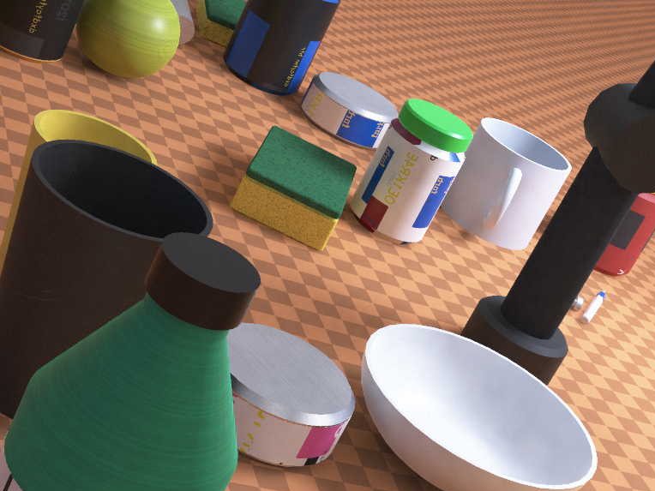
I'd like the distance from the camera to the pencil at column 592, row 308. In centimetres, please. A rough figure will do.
106
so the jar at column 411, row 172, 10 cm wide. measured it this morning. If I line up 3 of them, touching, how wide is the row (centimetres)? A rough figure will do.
30
